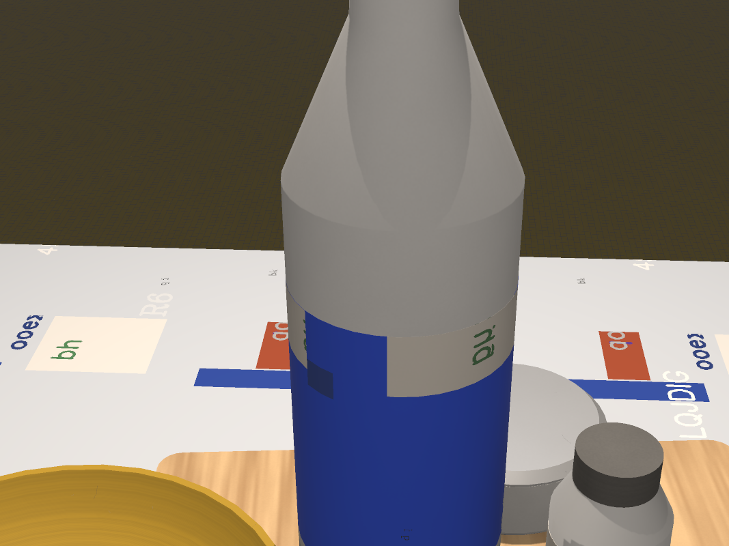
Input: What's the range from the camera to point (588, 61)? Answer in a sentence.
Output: Its depth is about 338.2 cm.
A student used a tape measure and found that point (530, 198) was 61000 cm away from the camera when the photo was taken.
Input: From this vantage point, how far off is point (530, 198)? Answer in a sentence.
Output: I think there's been a mix-up: it looks like 260.3 cm, not 61000 cm.
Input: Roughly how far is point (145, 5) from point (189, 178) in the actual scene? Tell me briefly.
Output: Just about 139.3 cm.
